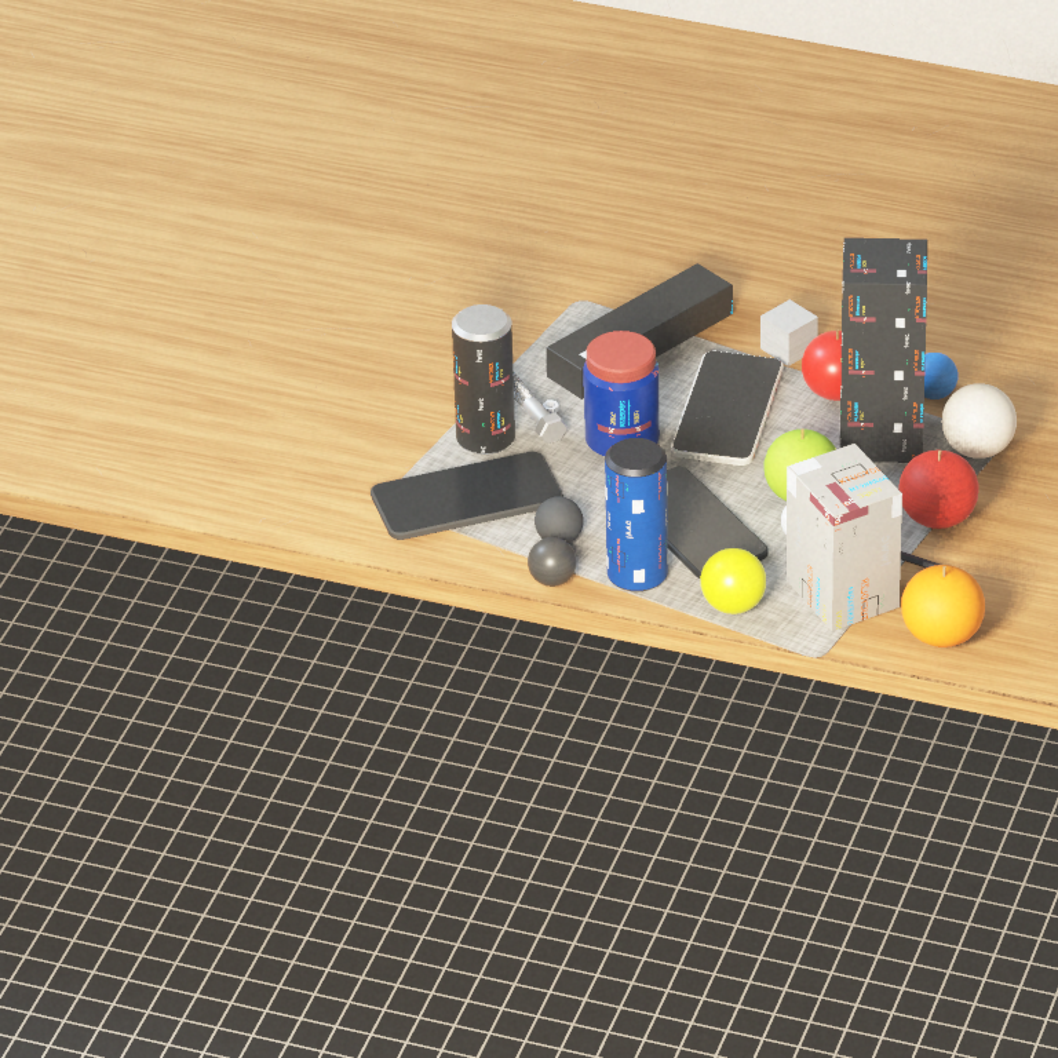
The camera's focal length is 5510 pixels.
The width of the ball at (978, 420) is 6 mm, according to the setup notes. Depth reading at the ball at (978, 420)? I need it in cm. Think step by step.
6 mm can't be right, so I'll go by the picture.
Physical span ≈ 6.5 cm
Endpoints: (942, 420), (1015, 420)
Apparent span = 1015 - 942 = 73 px
Distance from the camera = focal length * physical span / apparent span = 5510 * 6.5 / 73 = 490.6 cm
